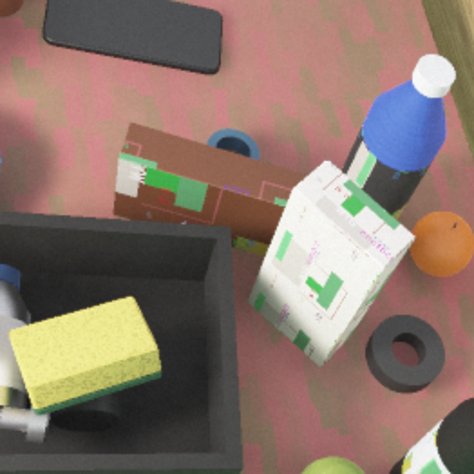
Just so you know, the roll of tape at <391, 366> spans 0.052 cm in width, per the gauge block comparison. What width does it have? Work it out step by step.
0.052 cm can't be right, so I'll go by the picture.
Distance from the camera ≈ 81.3 cm
Edge pixels: (378, 327), (431, 379)
Size in pixels = √((431 − 378)² + (379 − 327)²) = 74 px
Focal length ≈ 930 px
Physical size = distance from the camera × size in pixels / focal length = 81.3 × 74 / 930 = 6.5 cm
